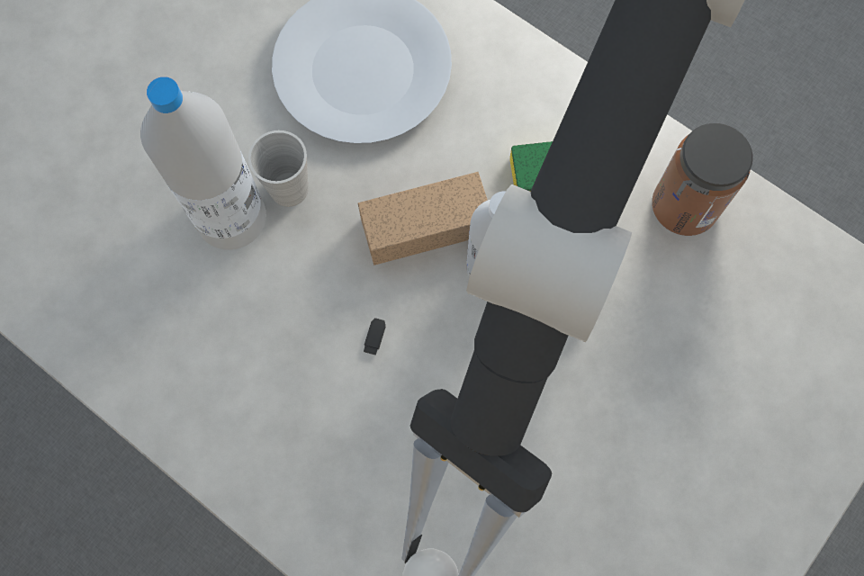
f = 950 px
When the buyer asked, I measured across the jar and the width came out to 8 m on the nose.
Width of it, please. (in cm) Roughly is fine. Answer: I think there's been a mix-up: it looks like 8 centimetres, not 8 m.
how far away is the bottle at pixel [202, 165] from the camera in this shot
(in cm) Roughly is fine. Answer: 95 centimetres
